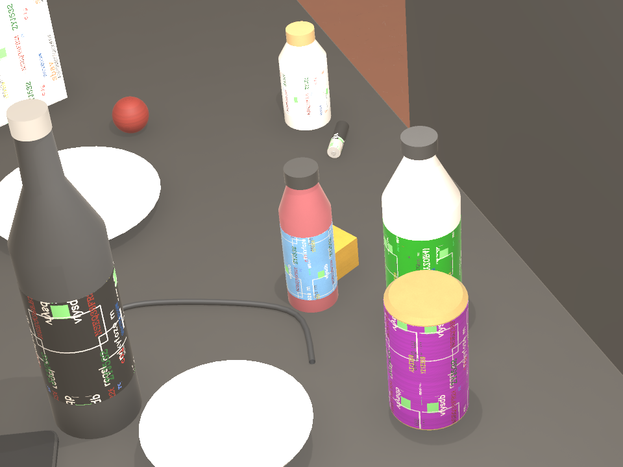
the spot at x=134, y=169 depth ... 143.6 centimetres
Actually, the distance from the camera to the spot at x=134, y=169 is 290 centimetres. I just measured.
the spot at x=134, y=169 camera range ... 290 centimetres
